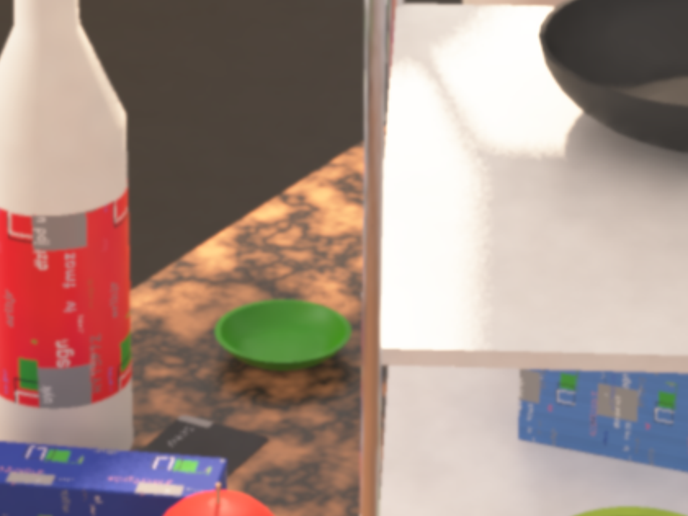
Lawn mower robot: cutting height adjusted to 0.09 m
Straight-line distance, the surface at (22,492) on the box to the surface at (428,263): 0.27 m.
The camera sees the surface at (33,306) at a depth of 1.71 m.
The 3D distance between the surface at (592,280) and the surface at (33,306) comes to 0.33 m.
